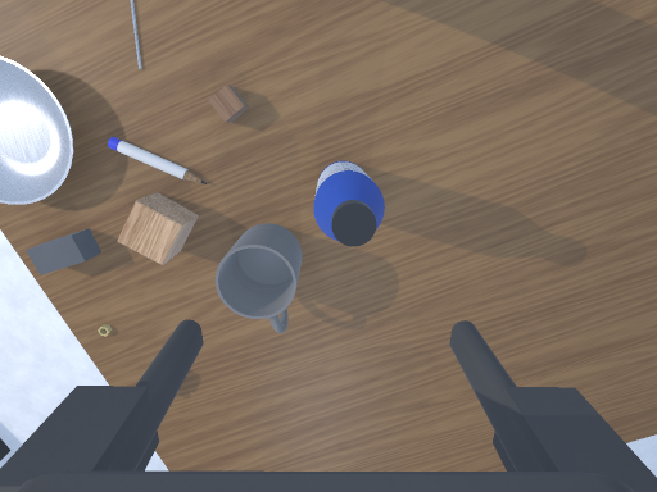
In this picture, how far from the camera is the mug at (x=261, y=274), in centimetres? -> Looks like 44 centimetres.
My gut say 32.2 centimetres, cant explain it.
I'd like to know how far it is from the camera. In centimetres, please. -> 44 centimetres from the camera.
